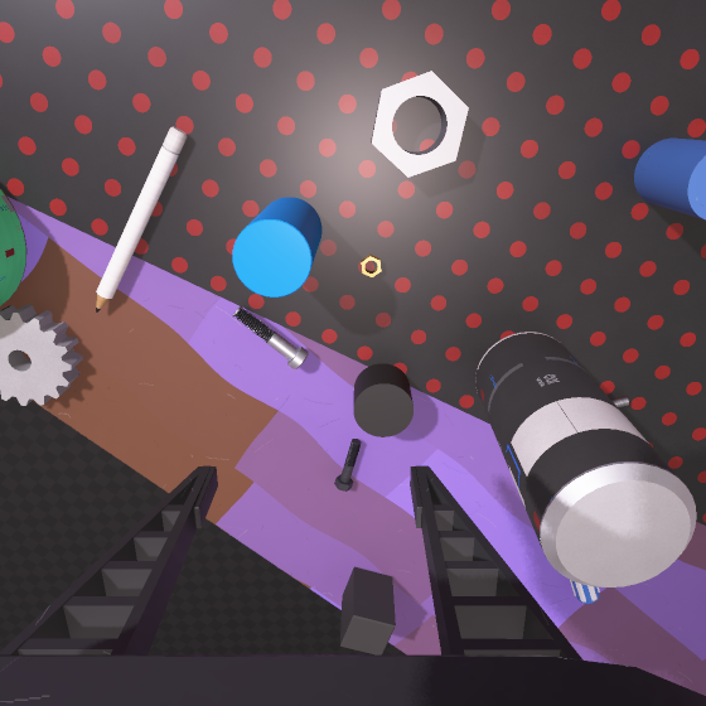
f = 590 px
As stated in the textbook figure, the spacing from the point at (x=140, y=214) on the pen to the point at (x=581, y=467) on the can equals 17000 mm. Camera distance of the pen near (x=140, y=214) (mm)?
around 285 mm
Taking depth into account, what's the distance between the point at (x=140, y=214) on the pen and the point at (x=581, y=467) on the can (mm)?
That 17000 mm doesn't fit this picture. I'd estimate 227 mm.
